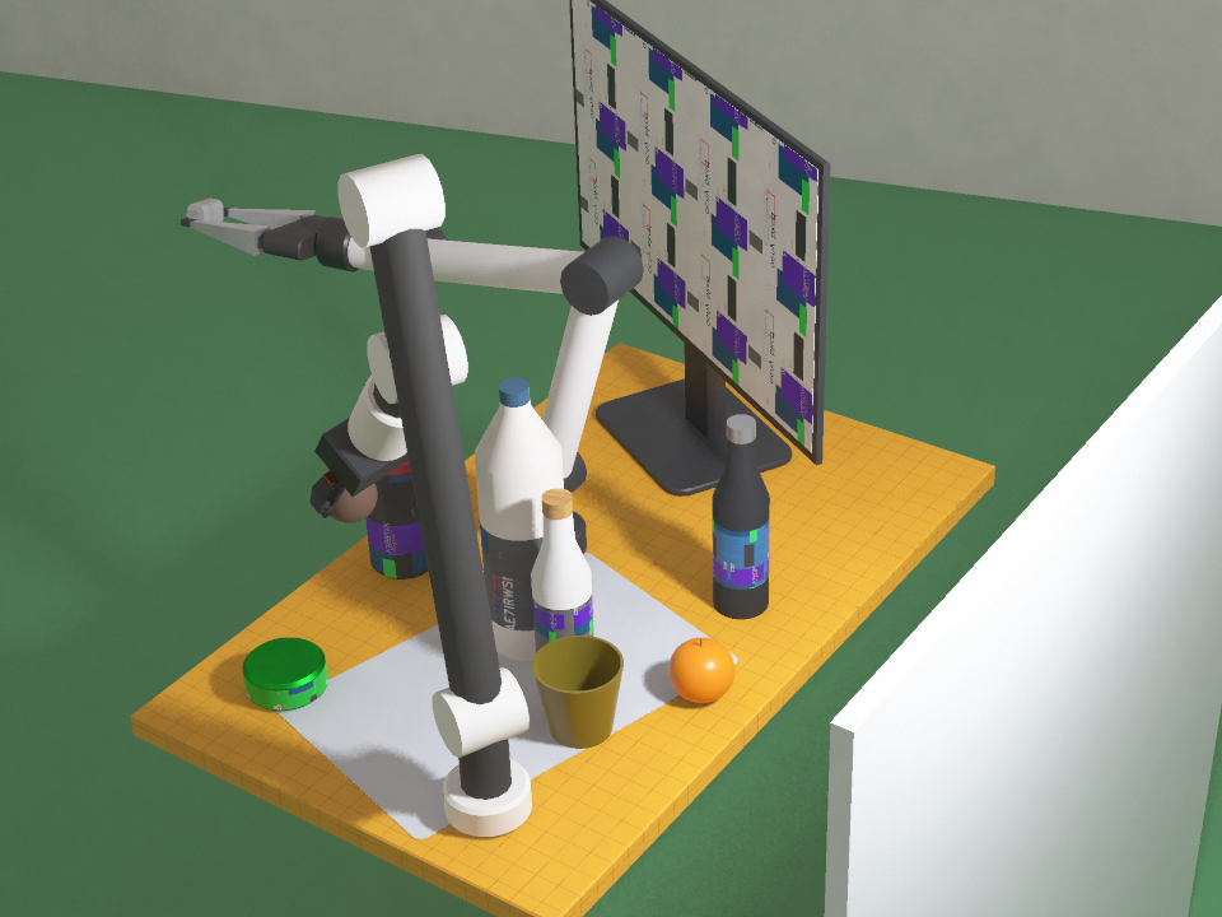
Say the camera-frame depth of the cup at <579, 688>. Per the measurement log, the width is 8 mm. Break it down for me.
8 mm can't be right, so I'll go by the picture.
Actual size ≈ 7.7 cm
Edges: (539, 692), (618, 692)
Size in the image = 618 − 539 = 79 px
Focal length ≈ 2200 px
Depth = focal length × actual size ÷ size in the image = 2200 × 7.7 ÷ 79 = 214.4 cm
